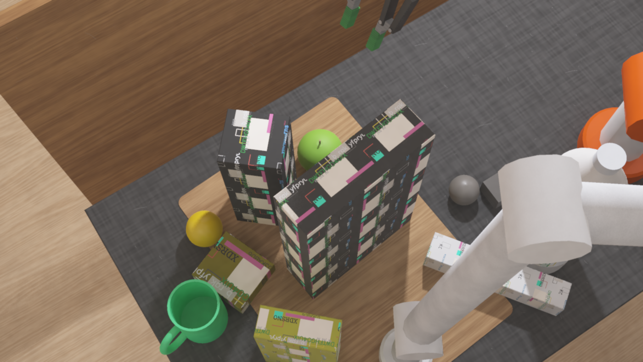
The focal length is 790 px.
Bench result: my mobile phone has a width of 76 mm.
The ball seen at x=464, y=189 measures 41 mm across.
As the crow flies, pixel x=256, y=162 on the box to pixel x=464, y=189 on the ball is 324 mm.
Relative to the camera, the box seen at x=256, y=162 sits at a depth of 920 mm.
